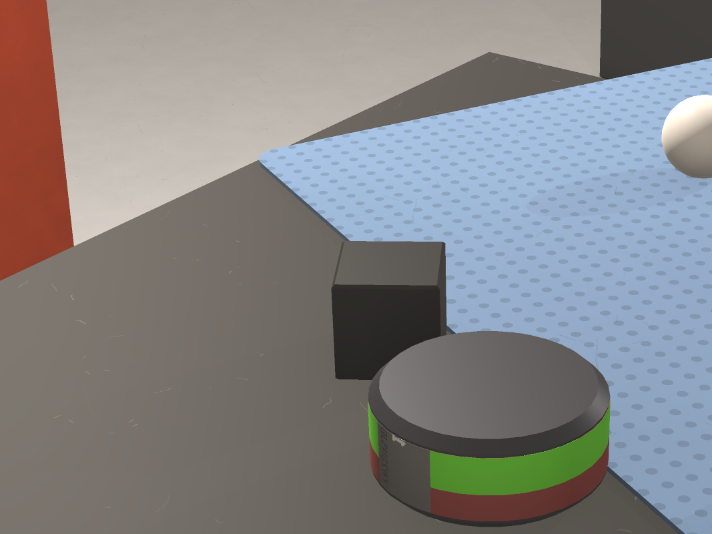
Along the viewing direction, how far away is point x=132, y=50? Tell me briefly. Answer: 351.9 centimeters or so.
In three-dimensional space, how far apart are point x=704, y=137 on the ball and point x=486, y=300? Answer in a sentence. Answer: That's roughly 15.5 centimeters.
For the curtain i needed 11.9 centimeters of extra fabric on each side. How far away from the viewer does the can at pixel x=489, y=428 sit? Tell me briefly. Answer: Close to 62.5 centimeters.
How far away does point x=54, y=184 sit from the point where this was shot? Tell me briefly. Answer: 201.8 centimeters or so.
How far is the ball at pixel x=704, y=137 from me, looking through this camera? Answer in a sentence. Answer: It's about 87.1 centimeters away.
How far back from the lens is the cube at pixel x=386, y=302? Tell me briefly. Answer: Maybe 71.7 centimeters.
